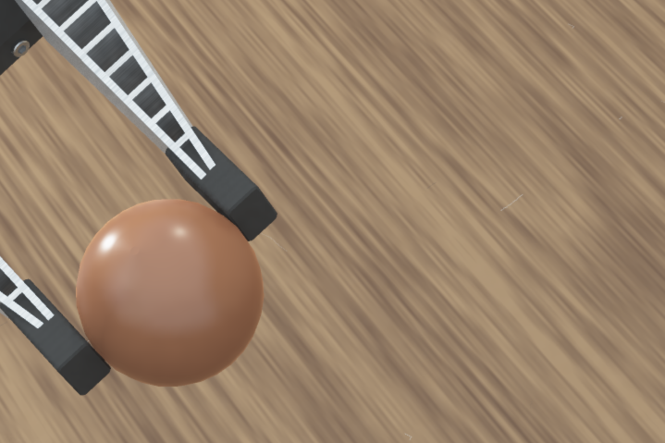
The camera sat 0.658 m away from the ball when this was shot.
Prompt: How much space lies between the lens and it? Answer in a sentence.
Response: The camera is separated from the ball by 0.658 m.

